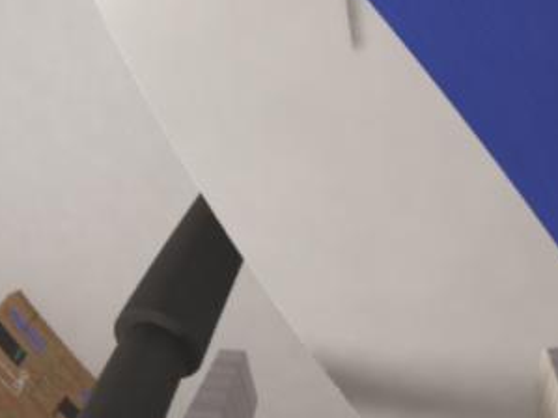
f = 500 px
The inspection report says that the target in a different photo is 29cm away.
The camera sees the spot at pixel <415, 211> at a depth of 35.6cm.
